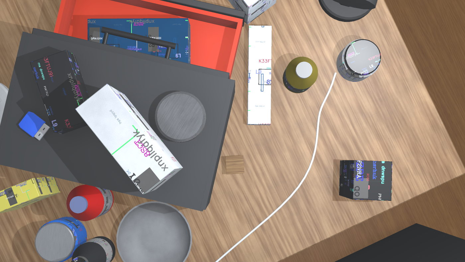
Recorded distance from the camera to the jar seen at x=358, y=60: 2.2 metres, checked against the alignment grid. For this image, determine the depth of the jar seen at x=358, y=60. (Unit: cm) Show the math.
Depth = 220.0 cm (from the question)
There's nothing to calculate: the depth is 220.0 cm.
